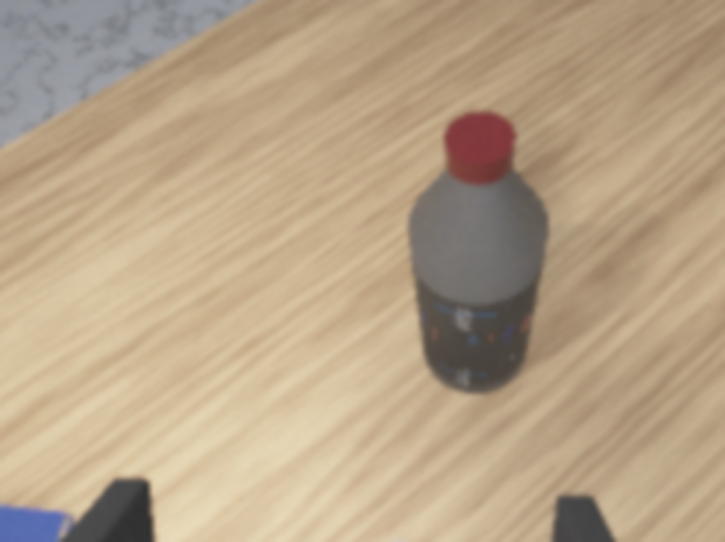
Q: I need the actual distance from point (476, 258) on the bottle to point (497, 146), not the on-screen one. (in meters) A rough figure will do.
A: 0.05 meters
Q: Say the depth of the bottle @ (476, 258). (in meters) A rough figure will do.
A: 0.3 meters
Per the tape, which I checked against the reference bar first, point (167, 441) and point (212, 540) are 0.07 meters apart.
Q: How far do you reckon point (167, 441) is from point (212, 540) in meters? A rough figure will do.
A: 0.07 meters
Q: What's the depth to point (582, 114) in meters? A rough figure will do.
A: 0.5 meters
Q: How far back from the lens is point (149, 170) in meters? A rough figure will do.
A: 0.53 meters
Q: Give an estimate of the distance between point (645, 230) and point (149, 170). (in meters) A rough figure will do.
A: 0.37 meters
